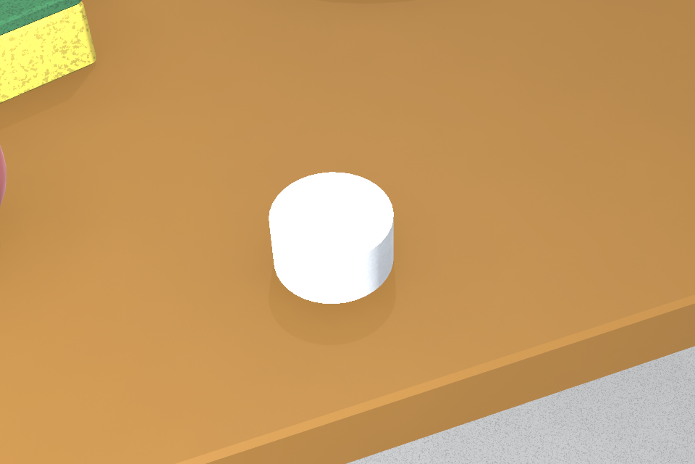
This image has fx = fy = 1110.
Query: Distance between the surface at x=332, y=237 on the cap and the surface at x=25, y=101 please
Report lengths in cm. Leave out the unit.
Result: 16.2
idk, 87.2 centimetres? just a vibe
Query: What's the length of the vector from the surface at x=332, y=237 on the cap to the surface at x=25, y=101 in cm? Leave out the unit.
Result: 16.2
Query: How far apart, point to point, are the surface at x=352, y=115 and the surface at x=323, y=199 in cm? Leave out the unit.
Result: 7.2
